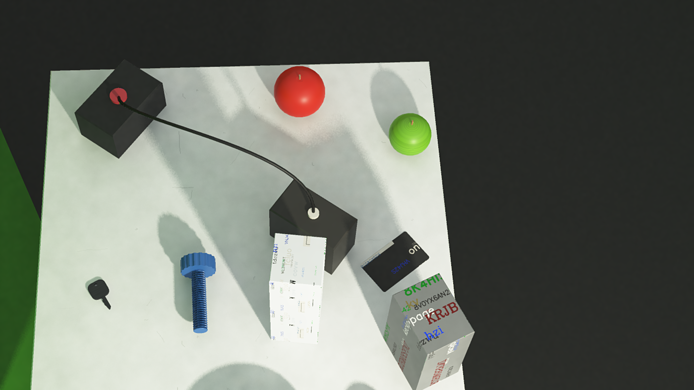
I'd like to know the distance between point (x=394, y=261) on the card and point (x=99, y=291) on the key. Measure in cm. 41 cm.
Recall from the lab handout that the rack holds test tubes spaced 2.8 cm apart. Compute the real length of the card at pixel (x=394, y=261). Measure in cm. 8 cm.
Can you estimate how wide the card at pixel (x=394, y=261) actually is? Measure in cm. 5 cm.
